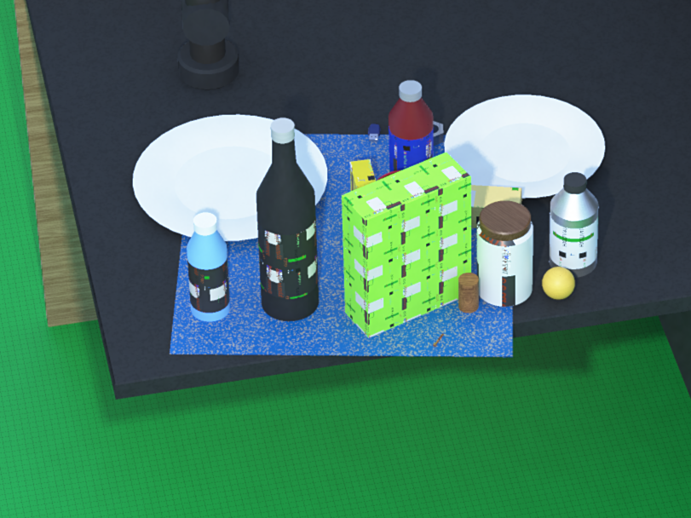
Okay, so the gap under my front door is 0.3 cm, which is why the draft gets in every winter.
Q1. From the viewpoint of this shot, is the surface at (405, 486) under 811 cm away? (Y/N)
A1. Y

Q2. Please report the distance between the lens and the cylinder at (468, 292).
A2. approx. 486 cm

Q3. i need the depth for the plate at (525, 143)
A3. approx. 513 cm

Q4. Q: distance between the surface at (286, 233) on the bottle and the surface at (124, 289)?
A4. approx. 28 cm

